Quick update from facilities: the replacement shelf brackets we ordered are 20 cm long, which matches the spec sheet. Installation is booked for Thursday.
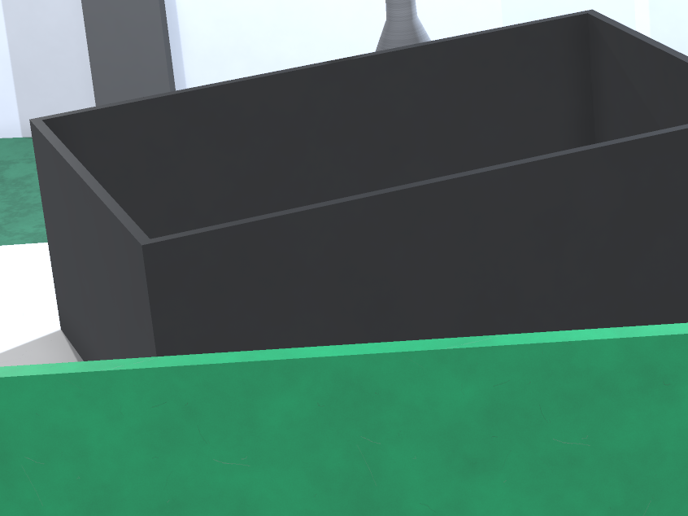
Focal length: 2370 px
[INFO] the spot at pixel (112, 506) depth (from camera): 181 cm
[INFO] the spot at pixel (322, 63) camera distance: 237 cm
